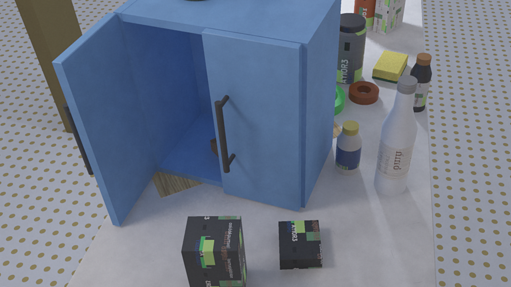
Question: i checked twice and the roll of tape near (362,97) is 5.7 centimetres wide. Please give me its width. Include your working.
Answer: Actual span = 5.7 cm (from the question)
So the width is 5.7 cm.
